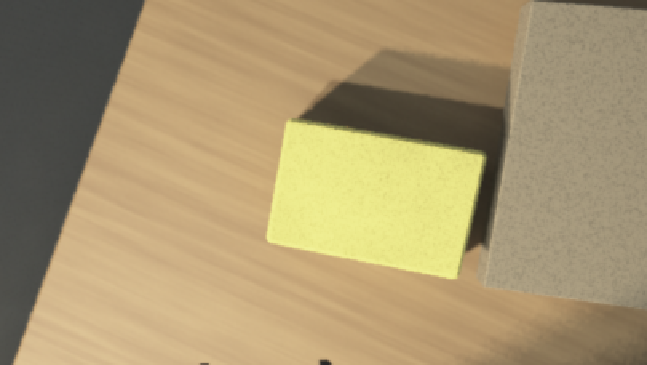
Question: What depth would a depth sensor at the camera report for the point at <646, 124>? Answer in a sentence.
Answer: In camera coordinates, the point at <646, 124> has a depth of 362 millimeters.

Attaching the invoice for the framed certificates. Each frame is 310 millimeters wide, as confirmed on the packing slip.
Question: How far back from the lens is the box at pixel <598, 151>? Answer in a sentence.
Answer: The depth of the box at pixel <598, 151> is 365 millimeters.

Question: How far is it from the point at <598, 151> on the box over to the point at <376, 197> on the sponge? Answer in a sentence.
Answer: Going straight from the point at <598, 151> on the box to the point at <376, 197> on the sponge covers 121 millimeters.

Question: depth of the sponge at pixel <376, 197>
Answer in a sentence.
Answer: The depth of the sponge at pixel <376, 197> is 365 millimeters.

